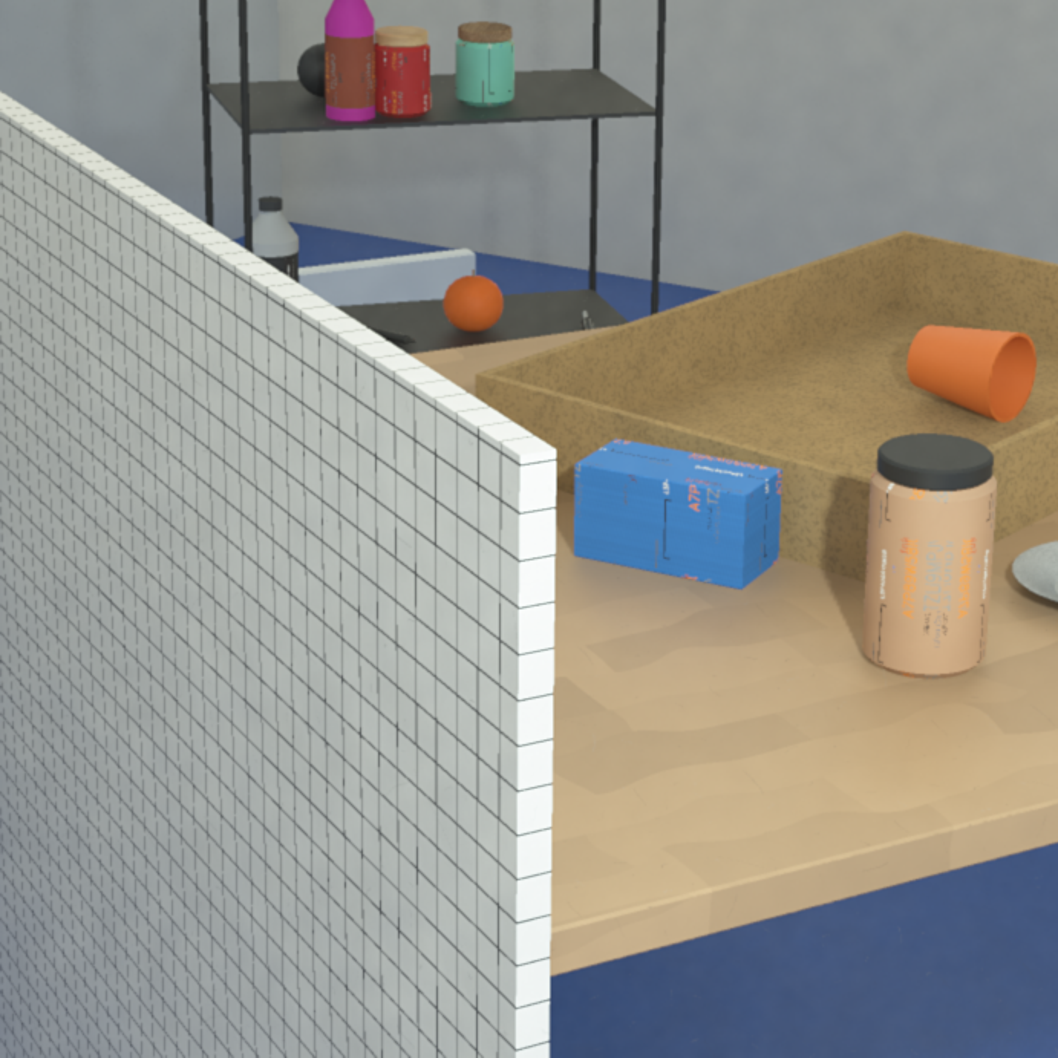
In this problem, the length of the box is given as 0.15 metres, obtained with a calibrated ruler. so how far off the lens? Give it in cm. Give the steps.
True size = 15.0 cm (given)
Endpoints: (575, 495), (778, 532)
Size in the image = sqrt((778 - 575)**2 + (532 - 495)**2) = 206 px
Focal length ~ 2860 px
Distance from the camera = focal length * true size / size in the image = 2860 * 15.0 / 206 = 208.3 cm
